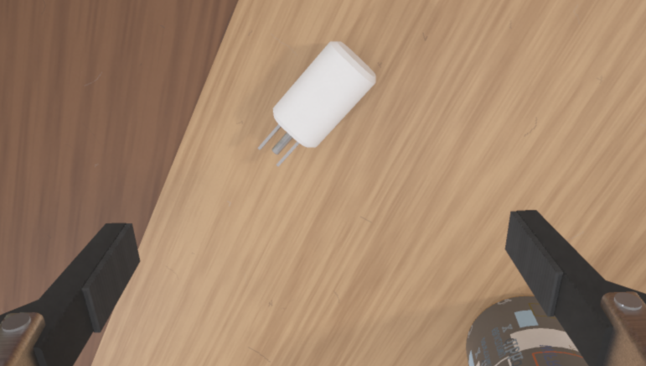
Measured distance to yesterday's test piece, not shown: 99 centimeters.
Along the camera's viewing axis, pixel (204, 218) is 30 centimeters out.
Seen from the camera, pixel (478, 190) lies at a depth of 27 centimeters.
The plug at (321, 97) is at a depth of 24 centimeters.
